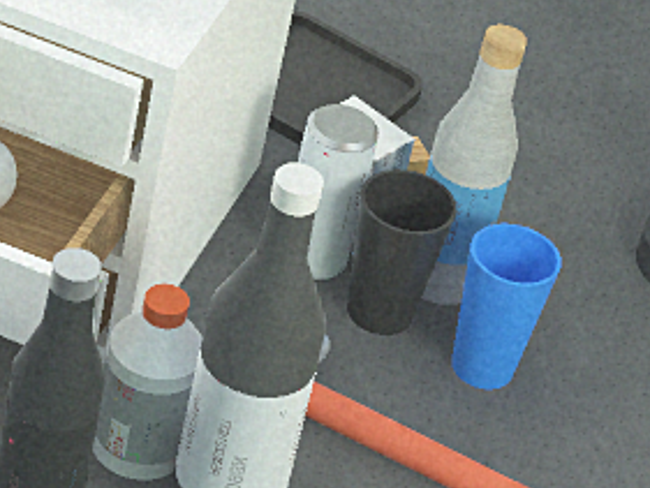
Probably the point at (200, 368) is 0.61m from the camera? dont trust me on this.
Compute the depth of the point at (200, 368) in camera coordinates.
1.8m
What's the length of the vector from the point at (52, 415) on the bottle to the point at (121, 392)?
0.11m
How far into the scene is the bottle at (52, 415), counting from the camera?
1.77m
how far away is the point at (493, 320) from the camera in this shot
1.99m
